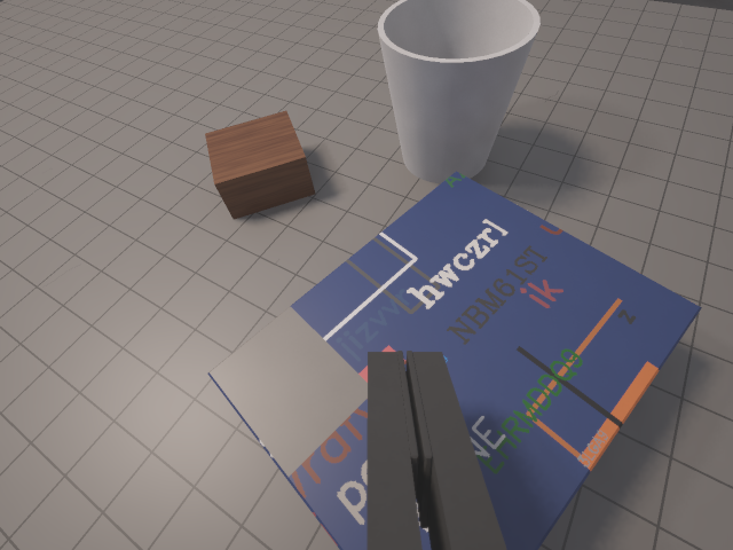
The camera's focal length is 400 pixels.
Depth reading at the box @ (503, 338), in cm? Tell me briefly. 14.5 centimetres or so.
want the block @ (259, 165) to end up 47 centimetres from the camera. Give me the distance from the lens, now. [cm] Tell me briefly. Looks like 22.4 centimetres.
